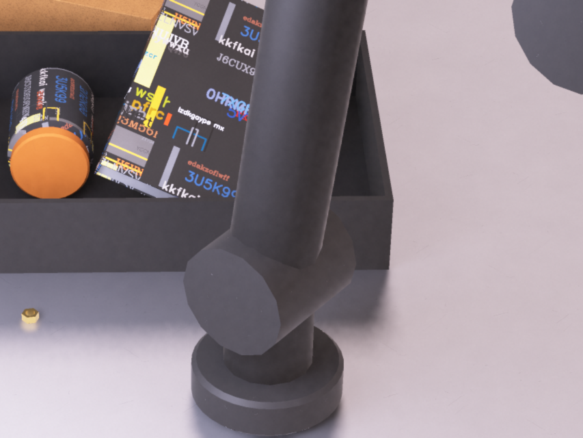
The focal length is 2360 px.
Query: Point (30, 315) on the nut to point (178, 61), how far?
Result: Approximately 0.9 feet.
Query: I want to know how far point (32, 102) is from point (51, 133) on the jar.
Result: Approximately 0.2 feet.
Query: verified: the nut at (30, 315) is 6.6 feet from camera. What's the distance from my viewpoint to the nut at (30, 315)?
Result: 6.6 feet.
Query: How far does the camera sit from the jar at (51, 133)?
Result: Approximately 7 feet.
